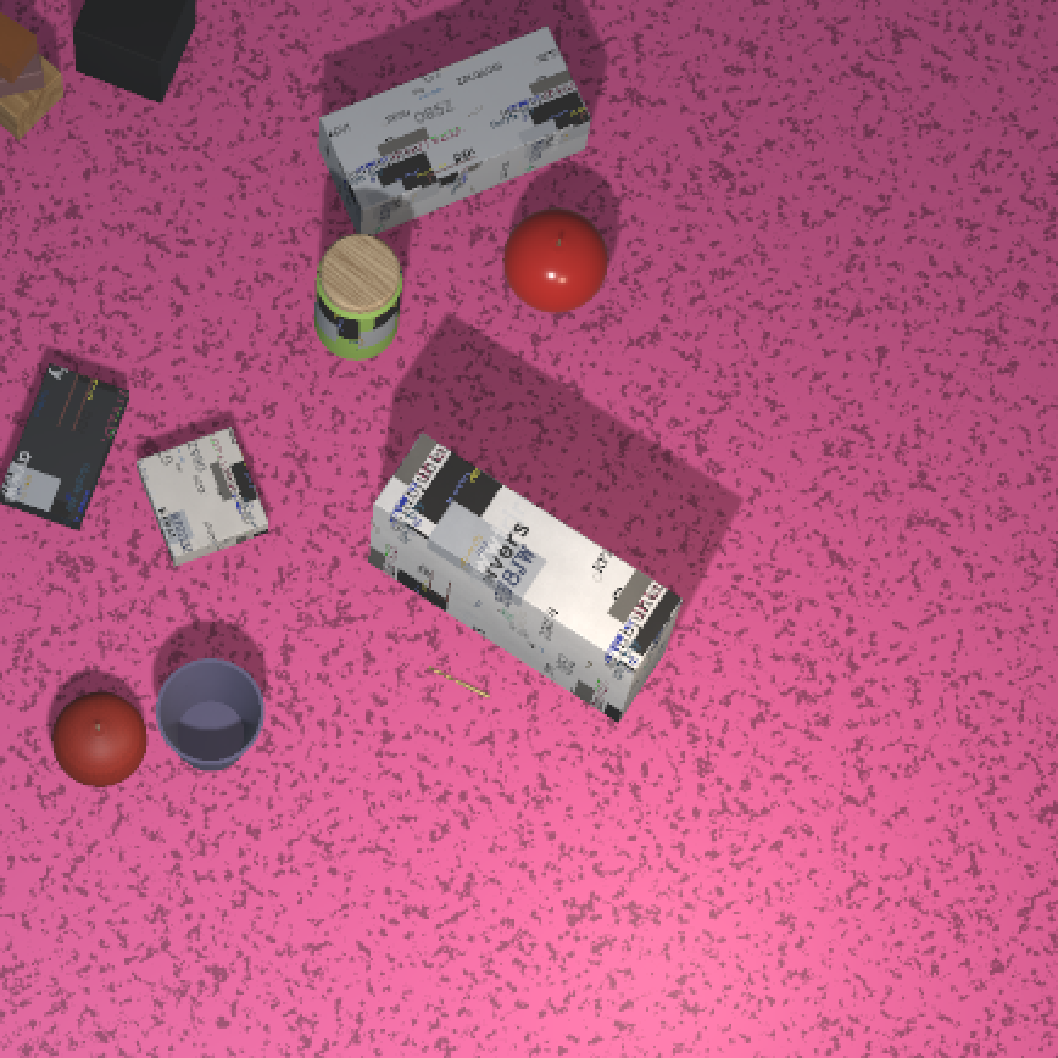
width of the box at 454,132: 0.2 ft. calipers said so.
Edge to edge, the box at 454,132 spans 0.2 ft.
